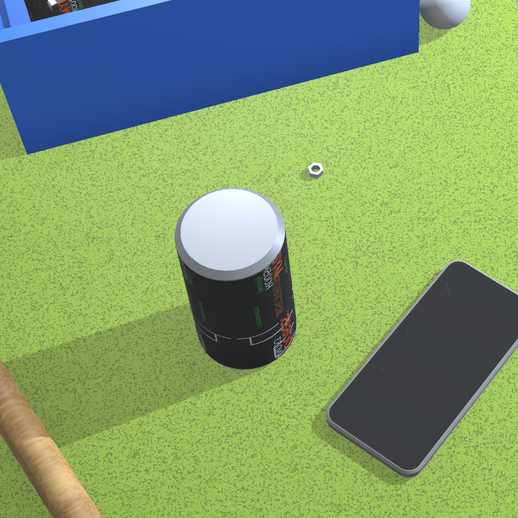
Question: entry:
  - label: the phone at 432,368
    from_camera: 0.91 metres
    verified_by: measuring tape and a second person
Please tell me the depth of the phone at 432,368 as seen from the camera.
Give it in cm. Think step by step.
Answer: Depth = 91.0 cm (as stated)
So the depth is 91.0 cm.
